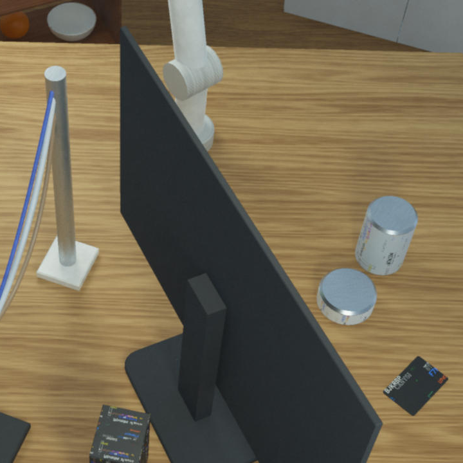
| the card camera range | 1.5 m |
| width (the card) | 0.05 m |
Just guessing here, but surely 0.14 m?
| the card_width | 0.05 m |
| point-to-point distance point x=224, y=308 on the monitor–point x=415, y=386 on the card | 0.41 m |
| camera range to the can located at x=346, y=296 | 1.55 m |
